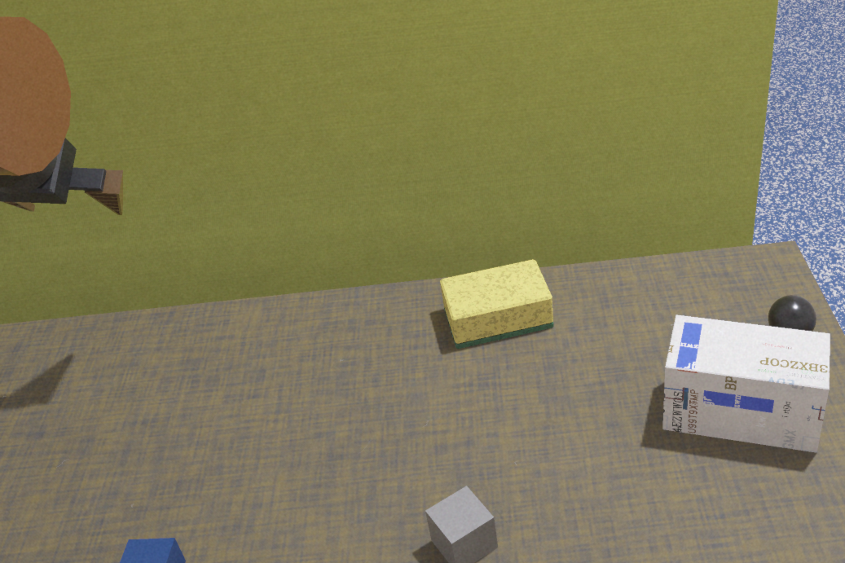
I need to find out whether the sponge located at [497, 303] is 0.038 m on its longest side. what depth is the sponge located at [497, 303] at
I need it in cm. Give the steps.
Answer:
Physical span ~ 10.0 cm
Edges: (446, 314), (549, 291)
Apparent span = sqrt((549 - 446)**2 + (314 - 291)**2) = 106 px
Focal length ~ 950 px
Depth = focal length * physical span / apparent span = 950 * 10.0 / 106 = 89.6 cm
